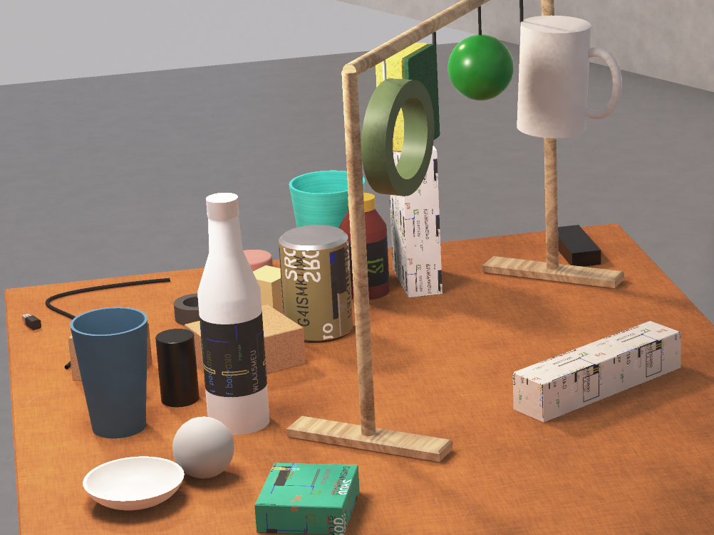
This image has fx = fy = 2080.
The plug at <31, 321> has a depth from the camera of 2.3 m.
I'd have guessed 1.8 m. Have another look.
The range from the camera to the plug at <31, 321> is 2.3 m.
